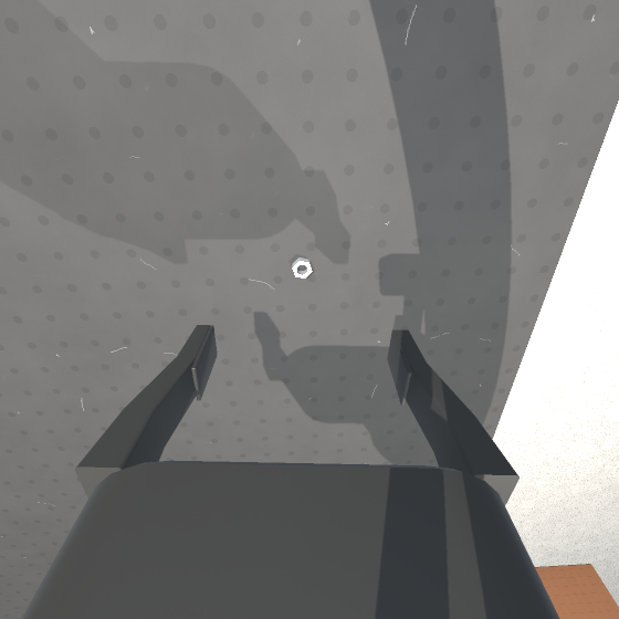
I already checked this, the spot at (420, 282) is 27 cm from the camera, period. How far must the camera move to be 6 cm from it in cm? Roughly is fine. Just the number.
21
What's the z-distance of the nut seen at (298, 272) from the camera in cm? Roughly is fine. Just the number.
26
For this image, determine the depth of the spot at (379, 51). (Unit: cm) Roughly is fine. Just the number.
19
